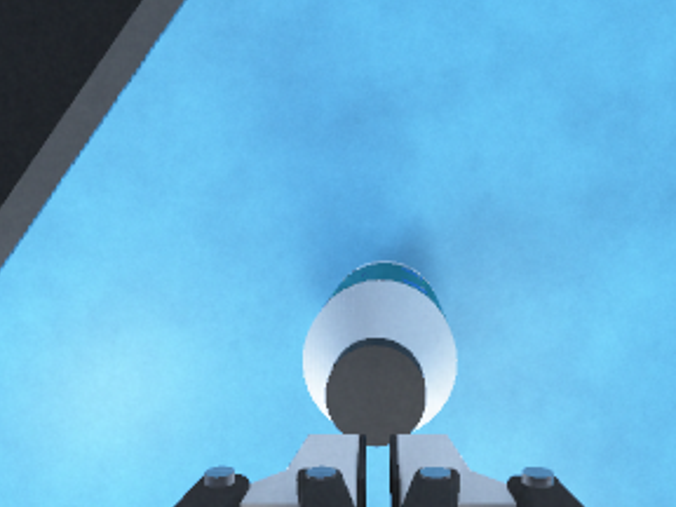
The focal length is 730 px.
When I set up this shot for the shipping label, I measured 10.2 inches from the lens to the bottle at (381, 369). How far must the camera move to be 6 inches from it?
4.2 inches

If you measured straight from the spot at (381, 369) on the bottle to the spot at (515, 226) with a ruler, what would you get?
About 8.1 inches

